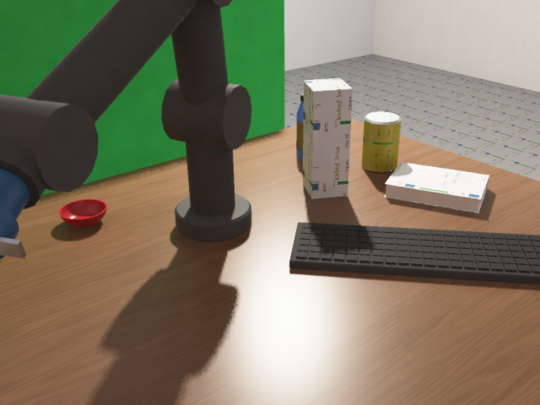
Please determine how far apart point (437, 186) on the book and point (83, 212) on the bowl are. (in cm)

Approximately 64.4 cm

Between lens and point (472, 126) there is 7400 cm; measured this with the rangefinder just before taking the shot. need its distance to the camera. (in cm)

It looks closer to 366.7 cm, so I'd double-check that 7400 cm.

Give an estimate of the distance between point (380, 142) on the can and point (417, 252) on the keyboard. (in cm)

Approximately 35 cm

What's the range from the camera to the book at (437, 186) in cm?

Approximately 112.5 cm

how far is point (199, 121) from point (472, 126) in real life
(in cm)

Approximately 305.8 cm

